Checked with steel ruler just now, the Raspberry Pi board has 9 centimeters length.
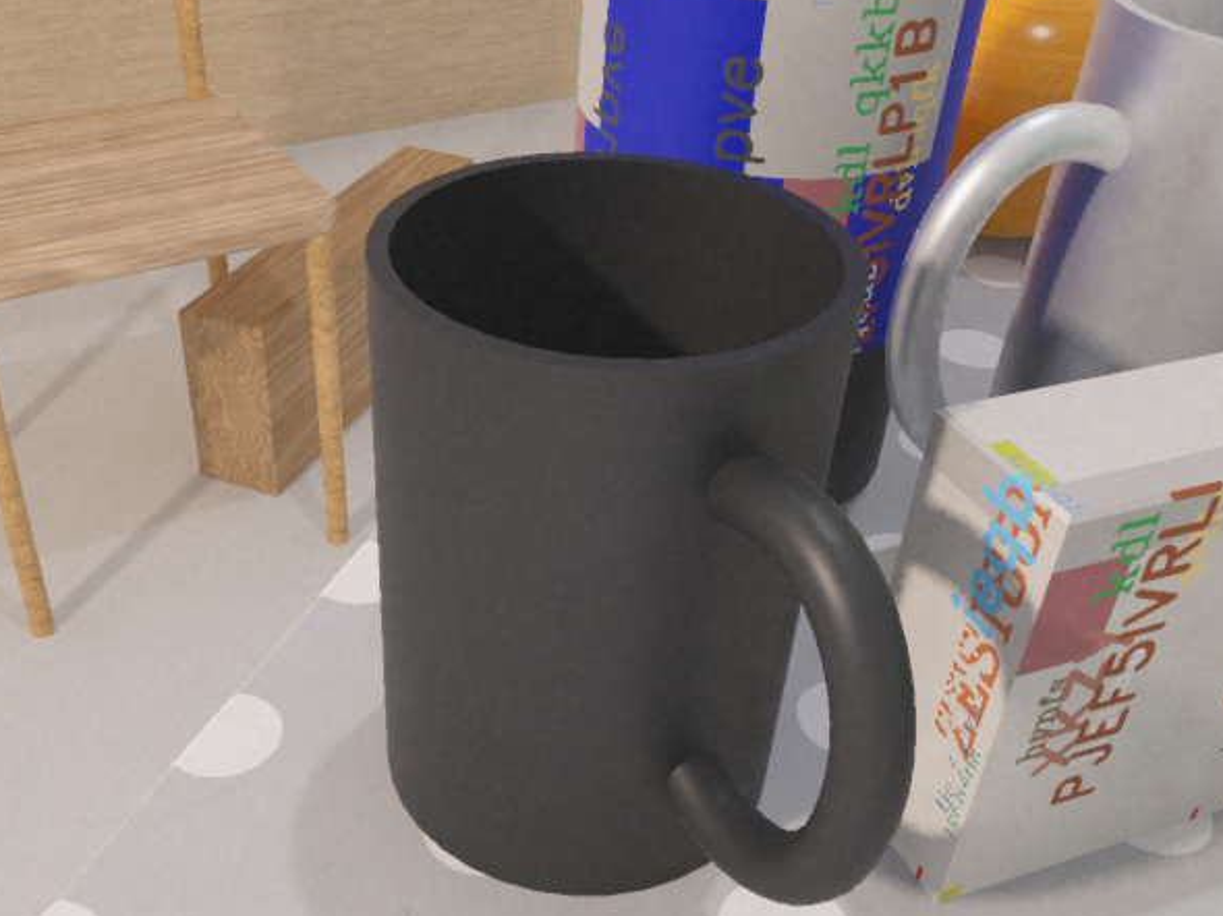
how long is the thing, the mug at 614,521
close to 11.4 centimeters

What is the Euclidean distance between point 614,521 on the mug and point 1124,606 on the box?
Close to 7.2 centimeters.

